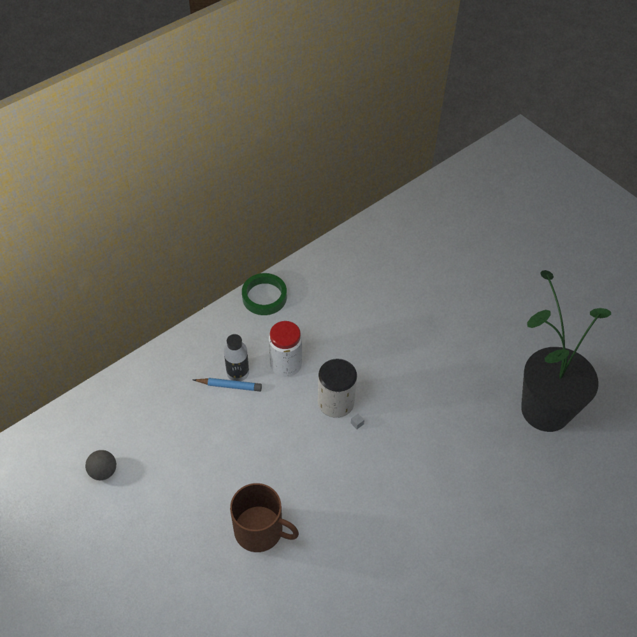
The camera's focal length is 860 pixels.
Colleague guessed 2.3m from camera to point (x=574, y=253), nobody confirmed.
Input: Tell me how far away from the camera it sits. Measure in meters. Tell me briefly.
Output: The depth of point (x=574, y=253) is 1.97m.
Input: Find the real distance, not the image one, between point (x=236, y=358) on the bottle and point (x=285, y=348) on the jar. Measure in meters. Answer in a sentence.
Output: Taking depth into account, point (x=236, y=358) on the bottle and point (x=285, y=348) on the jar are 0.1m apart.
